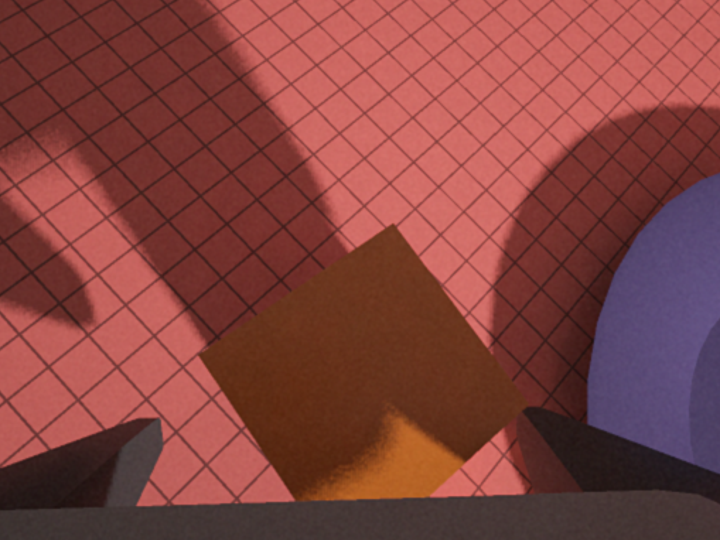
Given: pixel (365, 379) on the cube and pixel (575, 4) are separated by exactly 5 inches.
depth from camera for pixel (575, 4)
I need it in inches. 6
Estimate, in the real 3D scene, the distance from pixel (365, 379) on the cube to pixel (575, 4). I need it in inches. 5
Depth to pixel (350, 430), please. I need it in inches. 3
